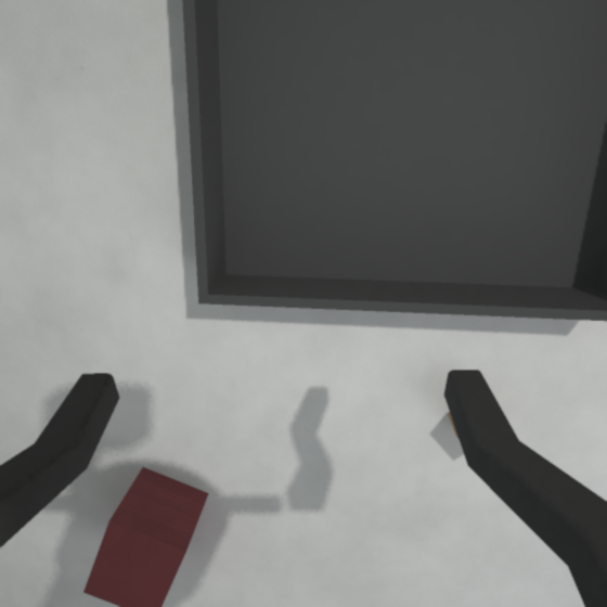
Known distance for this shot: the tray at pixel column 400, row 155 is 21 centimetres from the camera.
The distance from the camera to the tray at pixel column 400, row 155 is 21 centimetres.
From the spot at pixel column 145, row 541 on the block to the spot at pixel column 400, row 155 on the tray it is 22.1 centimetres.
